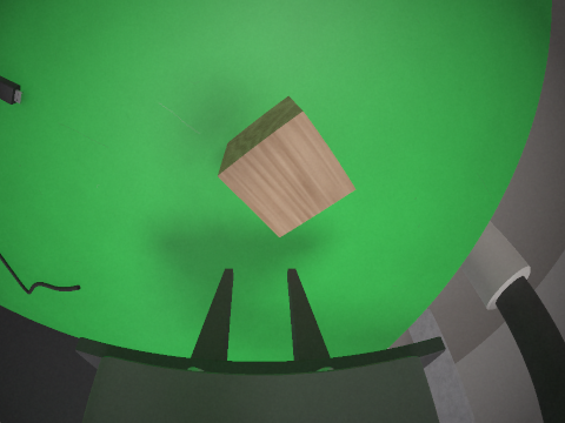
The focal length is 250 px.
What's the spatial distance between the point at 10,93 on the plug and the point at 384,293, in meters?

~0.334 meters.

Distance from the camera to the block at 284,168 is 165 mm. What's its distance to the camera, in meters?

0.165 meters.

